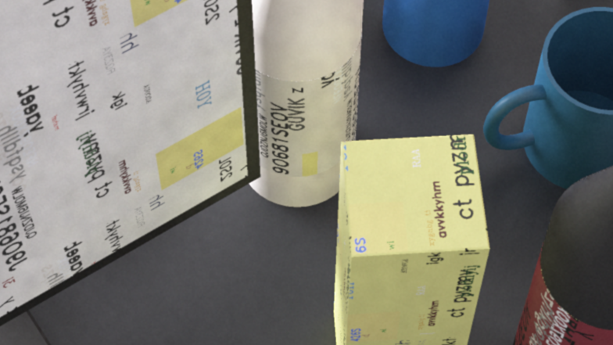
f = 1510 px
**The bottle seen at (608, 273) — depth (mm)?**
747 millimetres

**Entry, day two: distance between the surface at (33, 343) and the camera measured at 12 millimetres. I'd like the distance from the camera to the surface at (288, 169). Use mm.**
951 millimetres

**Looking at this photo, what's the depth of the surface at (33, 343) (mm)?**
I think there's been a mix-up: it looks like 934 millimetres, not 12 millimetres.

